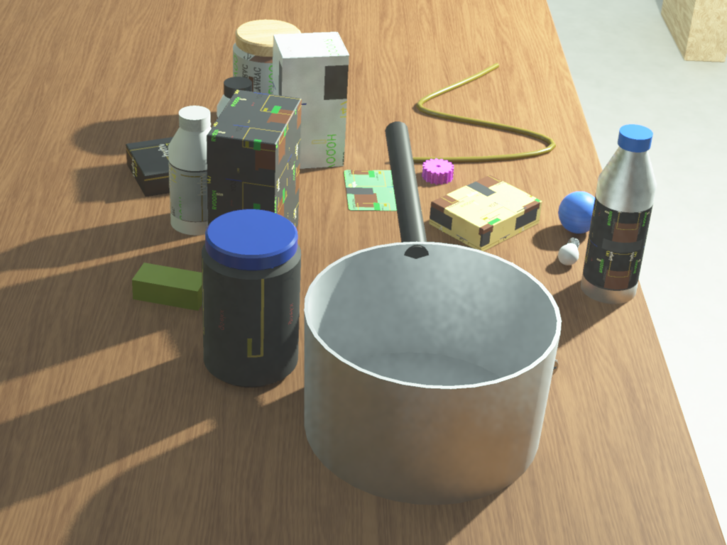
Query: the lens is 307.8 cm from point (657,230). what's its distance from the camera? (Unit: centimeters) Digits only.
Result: 307.8
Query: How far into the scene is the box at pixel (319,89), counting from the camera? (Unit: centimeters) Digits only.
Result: 141.9
